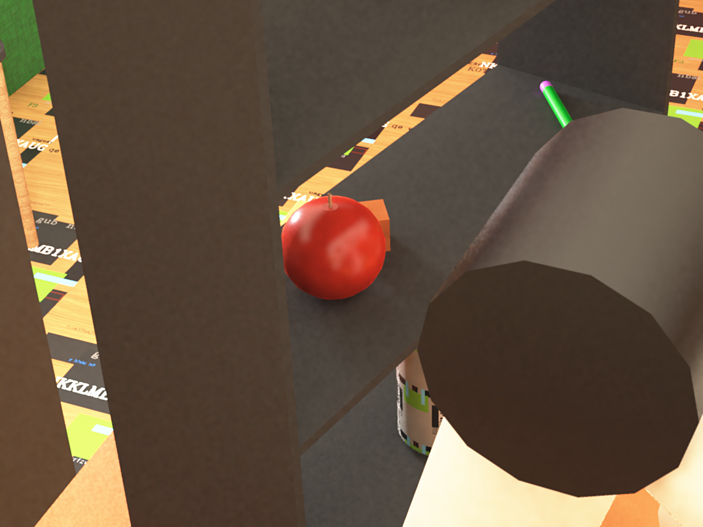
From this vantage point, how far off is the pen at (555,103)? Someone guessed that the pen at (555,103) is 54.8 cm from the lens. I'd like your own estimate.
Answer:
113.3 cm
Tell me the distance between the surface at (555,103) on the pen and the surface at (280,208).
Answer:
194.6 cm
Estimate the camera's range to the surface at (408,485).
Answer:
105.1 cm
